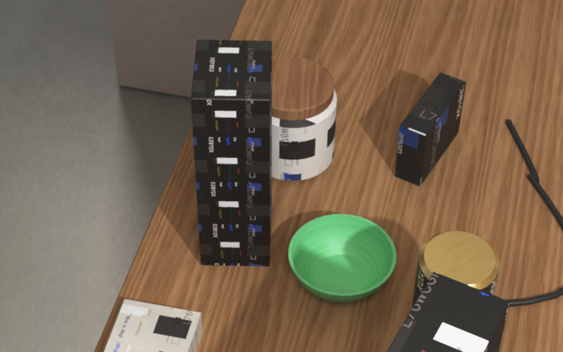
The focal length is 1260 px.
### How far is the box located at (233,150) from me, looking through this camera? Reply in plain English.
Roughly 107.3 centimeters from the viewpoint.

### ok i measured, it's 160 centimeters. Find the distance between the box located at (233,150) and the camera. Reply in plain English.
Depth: 160 centimeters.

